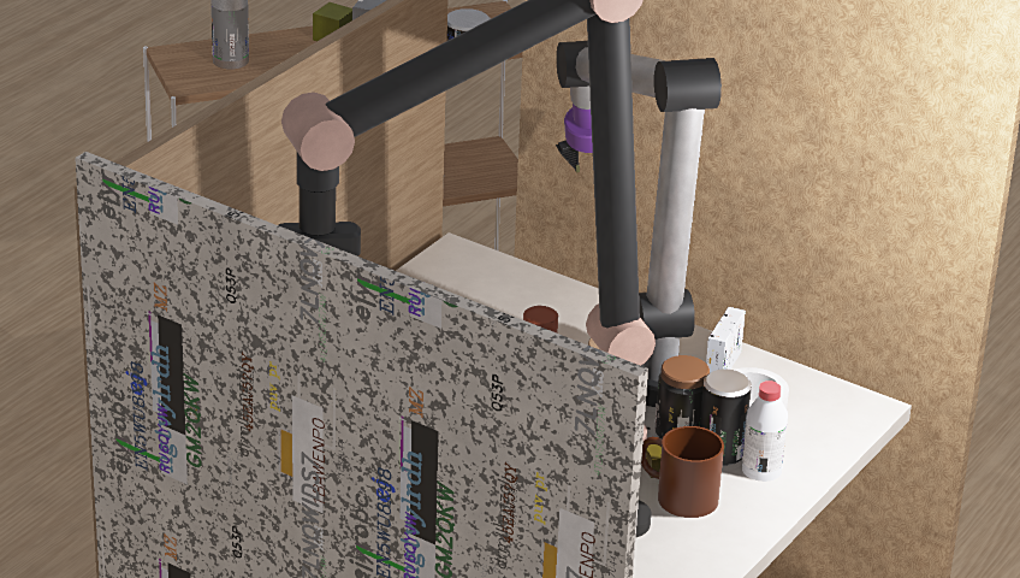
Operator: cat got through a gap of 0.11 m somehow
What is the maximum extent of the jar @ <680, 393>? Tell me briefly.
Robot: I make the jar @ <680, 393> about 0.1 m.
